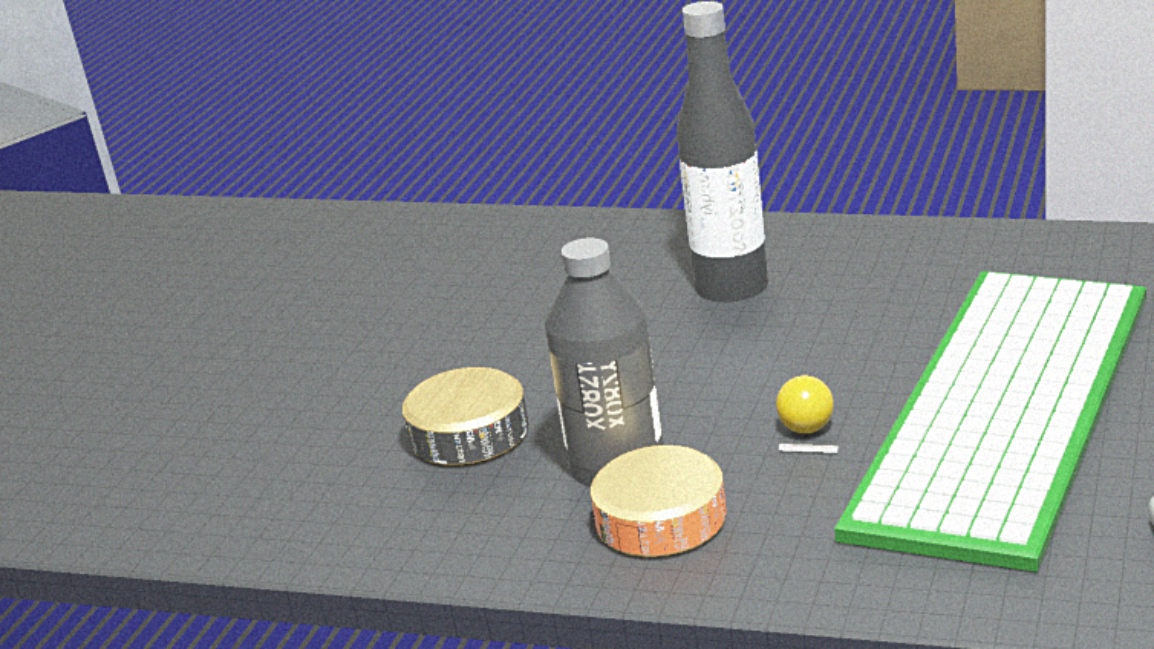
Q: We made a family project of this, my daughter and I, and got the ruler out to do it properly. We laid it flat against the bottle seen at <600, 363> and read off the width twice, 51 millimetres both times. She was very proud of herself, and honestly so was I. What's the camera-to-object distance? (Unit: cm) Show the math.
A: Real size ~ 5.1 cm (from the question)
Opposite edges: (553, 367), (650, 351)
Size in pixels = sqrt((650 - 553)**2 + (367 - 351)**2) = 98 px
Focal length ~ 1770 px
Depth = focal length * real size / size in pixels = 1770 * 5.1 / 98 = 92.1 cm
